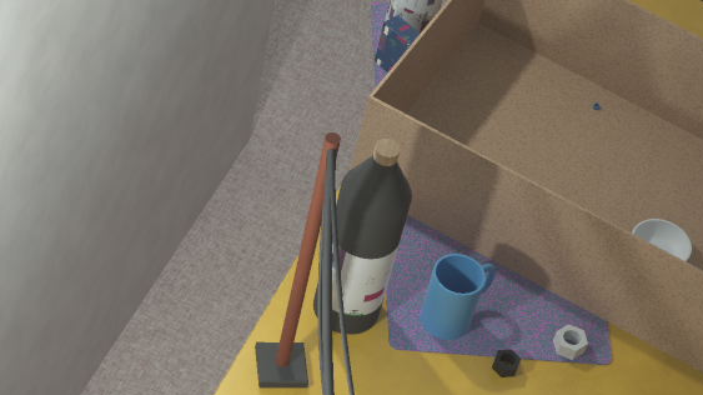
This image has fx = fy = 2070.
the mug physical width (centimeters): 7
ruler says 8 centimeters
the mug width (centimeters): 8
